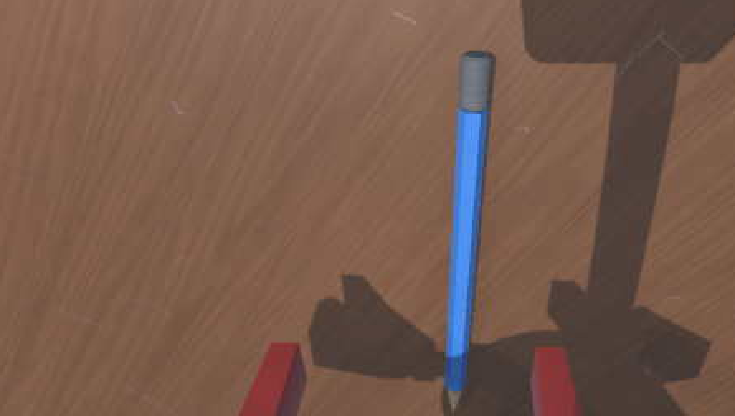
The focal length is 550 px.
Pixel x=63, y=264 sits 21 cm from the camera.
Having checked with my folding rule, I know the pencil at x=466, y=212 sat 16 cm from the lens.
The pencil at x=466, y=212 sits 16 cm from the camera.
